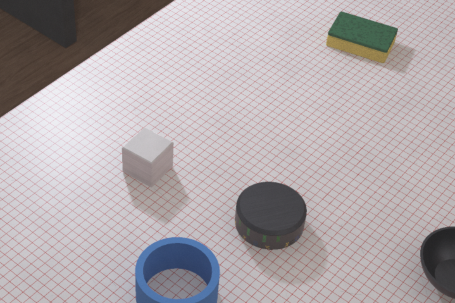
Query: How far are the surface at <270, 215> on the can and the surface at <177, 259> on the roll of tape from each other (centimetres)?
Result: approx 12.3cm
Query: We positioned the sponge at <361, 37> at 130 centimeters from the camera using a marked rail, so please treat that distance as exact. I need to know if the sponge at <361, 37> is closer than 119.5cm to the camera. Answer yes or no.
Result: No.
